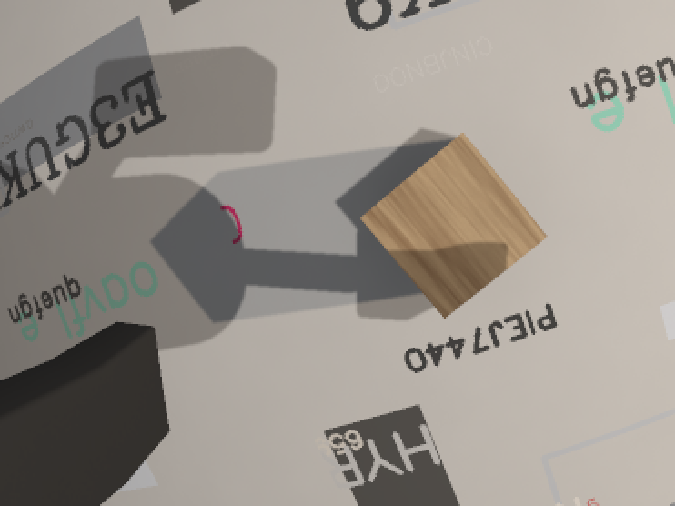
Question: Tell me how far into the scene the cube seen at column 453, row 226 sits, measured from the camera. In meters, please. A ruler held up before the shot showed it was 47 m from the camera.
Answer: That 47 m doesn't fit this picture. I'd estimate 0.202 m.

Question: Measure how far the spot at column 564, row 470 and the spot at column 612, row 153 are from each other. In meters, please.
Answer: Estimated: 0.158 m.

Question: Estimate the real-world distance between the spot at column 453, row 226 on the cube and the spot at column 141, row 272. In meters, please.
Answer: Just about 0.17 m.

